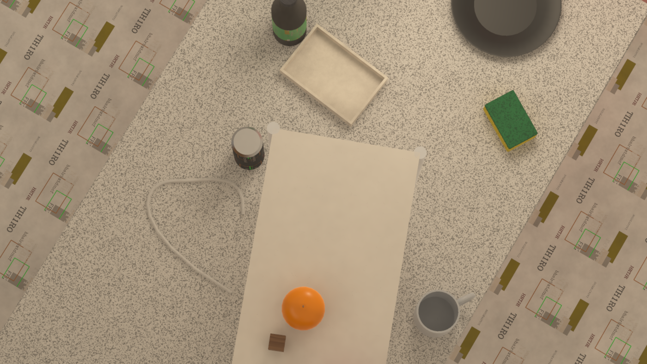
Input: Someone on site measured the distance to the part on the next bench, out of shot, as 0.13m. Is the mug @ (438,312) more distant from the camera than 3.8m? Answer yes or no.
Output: no
